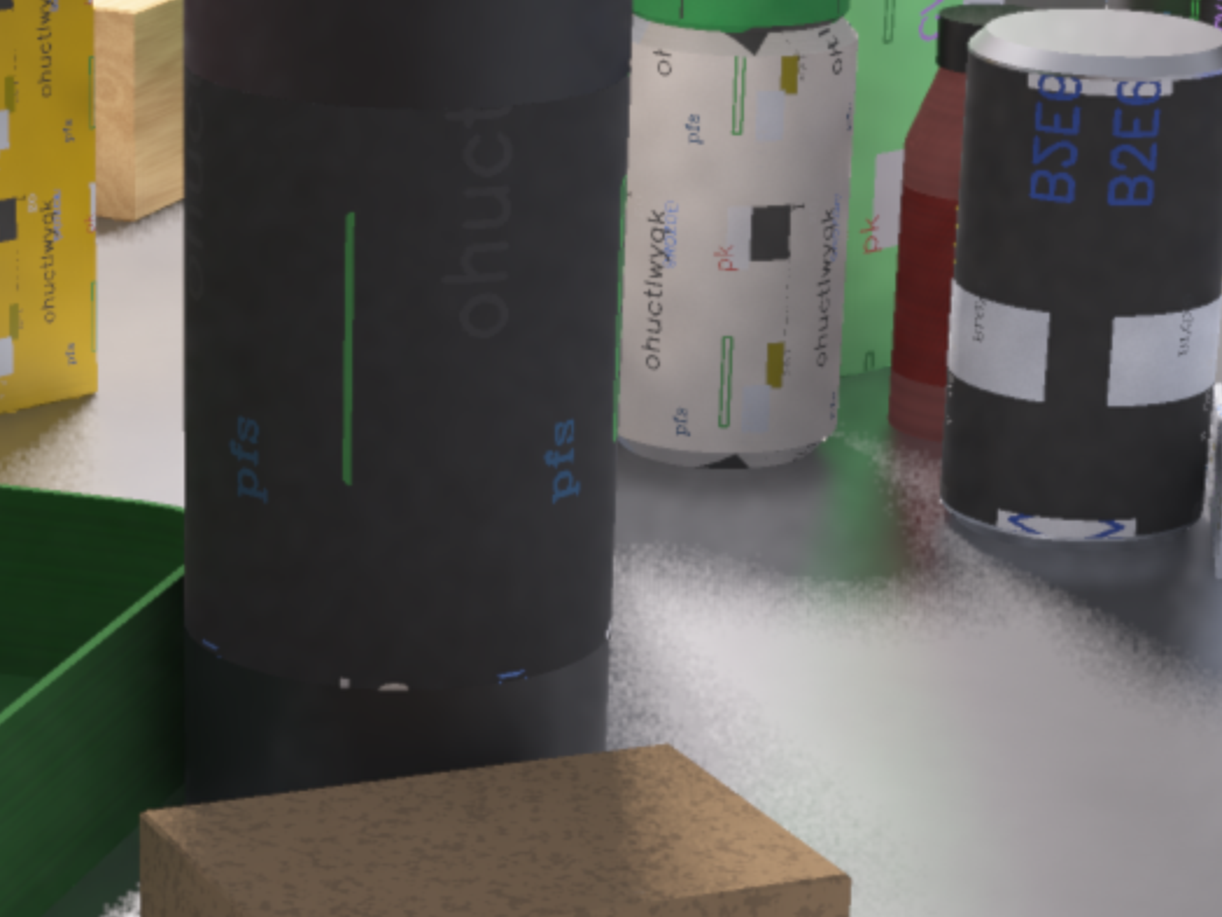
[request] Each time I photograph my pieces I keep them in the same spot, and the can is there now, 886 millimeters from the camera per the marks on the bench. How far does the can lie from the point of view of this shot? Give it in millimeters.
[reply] The depth is 886 millimeters.
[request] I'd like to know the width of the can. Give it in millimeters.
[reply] 52 millimeters
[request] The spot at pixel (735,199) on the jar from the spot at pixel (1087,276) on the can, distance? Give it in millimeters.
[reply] I get 83 millimeters.
